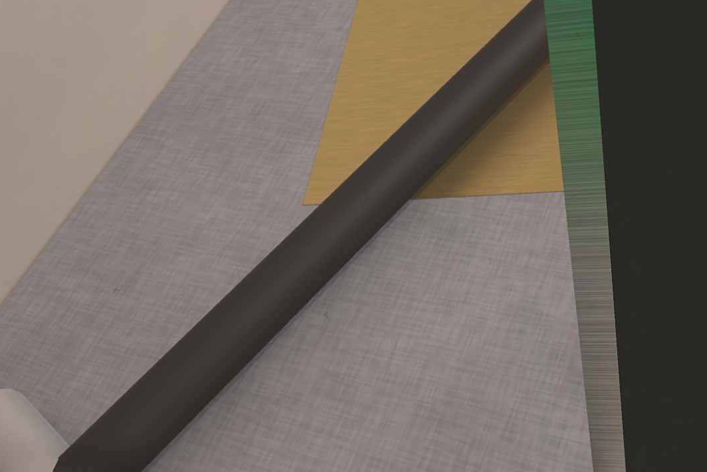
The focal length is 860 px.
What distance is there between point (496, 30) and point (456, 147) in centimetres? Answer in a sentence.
The straight-line distance between point (496, 30) and point (456, 147) is 9.1 centimetres.
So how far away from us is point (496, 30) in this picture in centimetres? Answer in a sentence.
Relative to the camera, point (496, 30) sits at a depth of 42.4 centimetres.
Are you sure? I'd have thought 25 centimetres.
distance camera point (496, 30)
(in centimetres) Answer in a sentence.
The distance from the camera to point (496, 30) is 42.4 centimetres.
